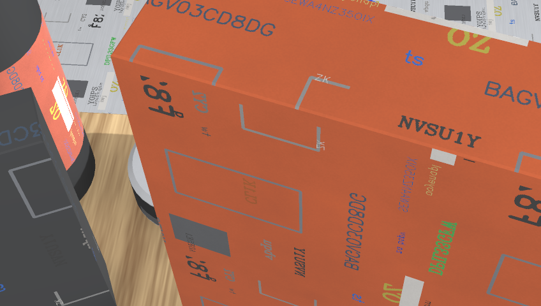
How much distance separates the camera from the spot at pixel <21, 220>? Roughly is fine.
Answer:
It's about 44 cm away.
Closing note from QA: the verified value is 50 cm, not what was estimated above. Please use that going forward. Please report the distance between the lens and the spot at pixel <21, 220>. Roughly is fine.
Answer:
50 cm from the camera.
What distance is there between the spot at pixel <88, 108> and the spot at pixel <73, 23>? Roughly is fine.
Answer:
26 cm
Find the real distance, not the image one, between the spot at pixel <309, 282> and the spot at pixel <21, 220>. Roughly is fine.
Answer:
It comes to 18 cm.
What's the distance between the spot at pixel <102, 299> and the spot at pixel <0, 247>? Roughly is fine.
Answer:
It comes to 11 cm.
